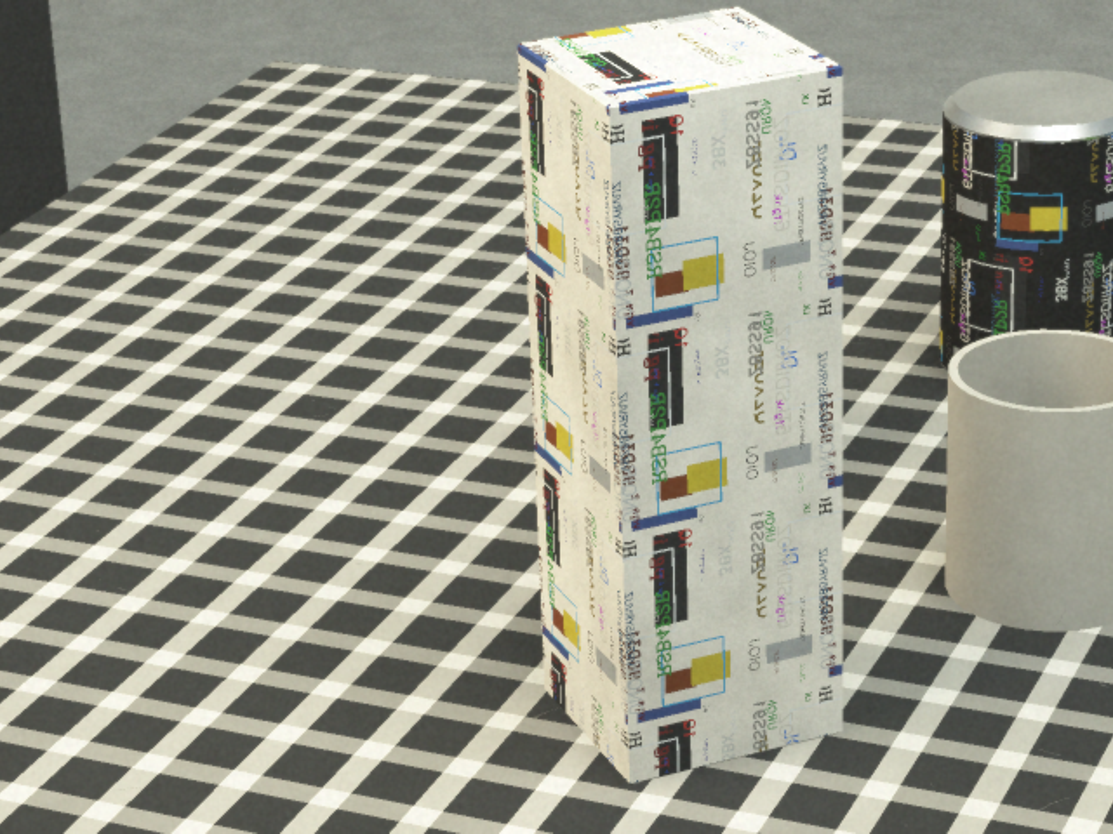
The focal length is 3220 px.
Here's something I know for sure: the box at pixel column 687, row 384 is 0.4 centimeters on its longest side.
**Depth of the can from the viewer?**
118.3 centimeters

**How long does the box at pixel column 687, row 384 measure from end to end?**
About 22.6 centimeters, going by the photo. Is 0.4 centimeters a typo?

